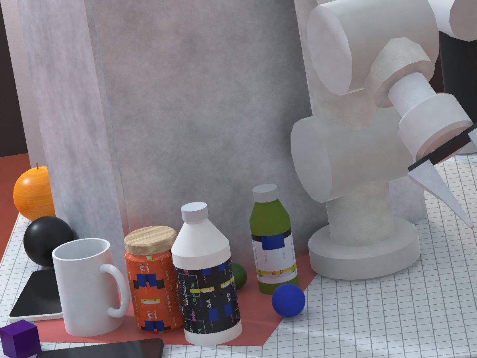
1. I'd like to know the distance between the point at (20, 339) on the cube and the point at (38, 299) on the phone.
0.16 m
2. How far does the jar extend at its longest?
0.13 m
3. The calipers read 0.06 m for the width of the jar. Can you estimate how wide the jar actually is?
0.06 m
